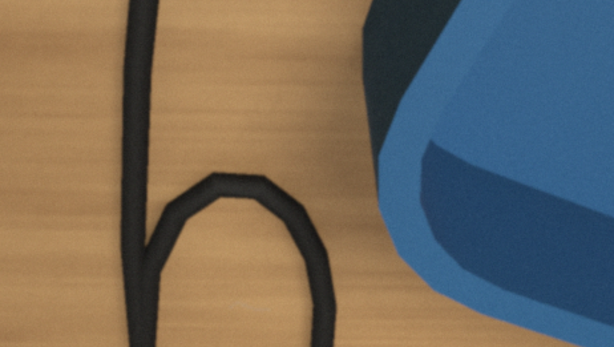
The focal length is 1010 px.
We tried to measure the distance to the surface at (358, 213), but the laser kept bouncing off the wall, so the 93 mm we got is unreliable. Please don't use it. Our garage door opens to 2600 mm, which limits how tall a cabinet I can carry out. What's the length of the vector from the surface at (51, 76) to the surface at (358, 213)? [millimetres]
About 56 mm, straight-line.
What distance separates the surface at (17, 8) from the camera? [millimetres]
The depth is 151 mm.
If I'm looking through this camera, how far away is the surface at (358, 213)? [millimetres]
176 mm.
